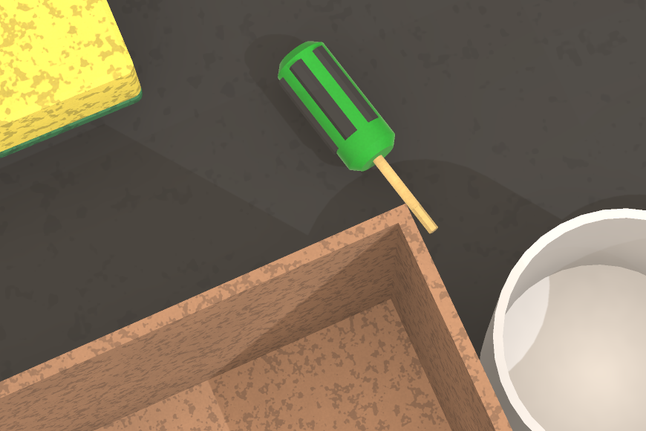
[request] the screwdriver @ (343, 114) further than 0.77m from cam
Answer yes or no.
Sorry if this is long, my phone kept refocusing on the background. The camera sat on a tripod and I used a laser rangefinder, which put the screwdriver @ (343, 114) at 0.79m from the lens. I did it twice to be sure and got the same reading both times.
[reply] Yes.
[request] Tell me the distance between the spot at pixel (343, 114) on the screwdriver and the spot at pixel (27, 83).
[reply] 0.117m.
